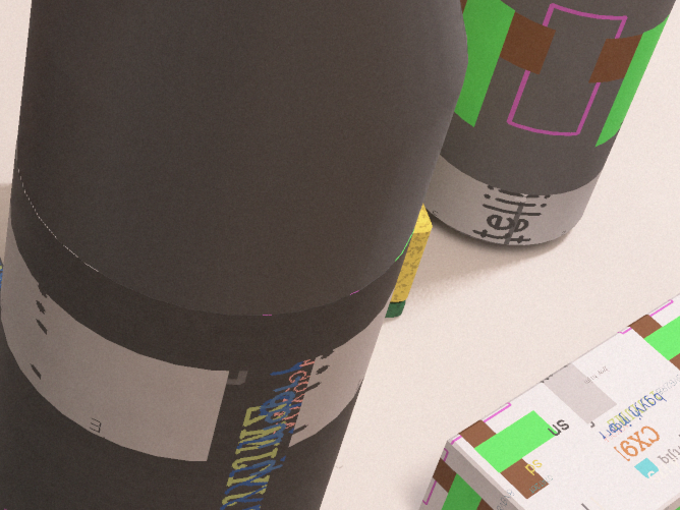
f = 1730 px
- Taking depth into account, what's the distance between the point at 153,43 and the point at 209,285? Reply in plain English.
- Between the point at 153,43 and the point at 209,285, the distance is 46 millimetres.
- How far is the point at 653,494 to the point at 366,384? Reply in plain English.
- Between the point at 653,494 and the point at 366,384, the distance is 93 millimetres.
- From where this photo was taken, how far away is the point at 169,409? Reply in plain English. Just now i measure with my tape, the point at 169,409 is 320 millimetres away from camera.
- The camera is separated from the point at 169,409 by 320 millimetres.
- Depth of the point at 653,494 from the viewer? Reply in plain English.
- In camera coordinates, the point at 653,494 has a depth of 446 millimetres.
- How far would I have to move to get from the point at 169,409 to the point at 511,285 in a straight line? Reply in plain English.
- Measured point to point, the point at 169,409 and the point at 511,285 are 239 millimetres apart.
